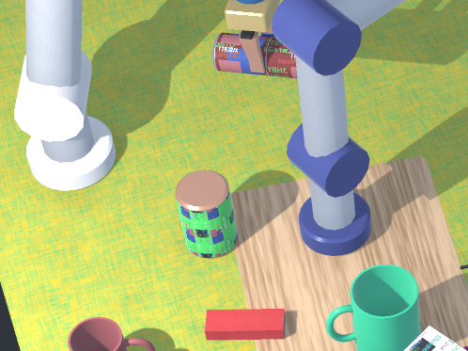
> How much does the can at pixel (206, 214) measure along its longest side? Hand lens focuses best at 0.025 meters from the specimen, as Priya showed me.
0.12 meters
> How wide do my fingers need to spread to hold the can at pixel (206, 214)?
0.07 meters
